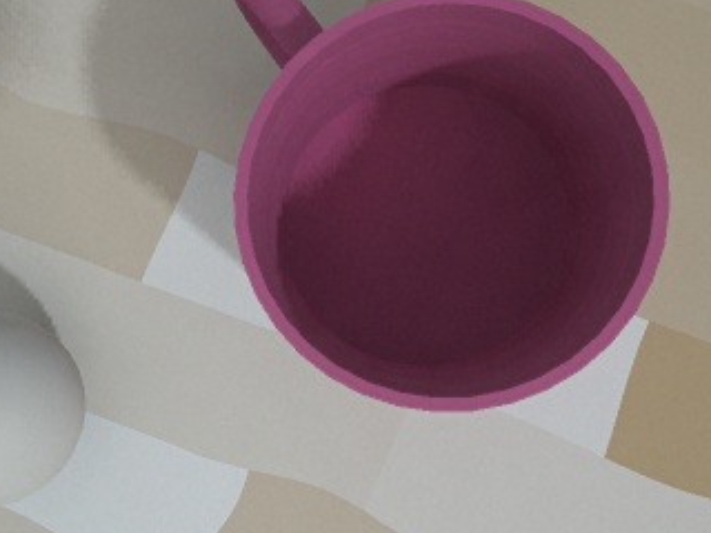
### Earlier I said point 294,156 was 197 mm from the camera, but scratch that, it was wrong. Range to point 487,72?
Point 487,72 sits about 244 mm away.

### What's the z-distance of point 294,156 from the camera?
About 259 mm.

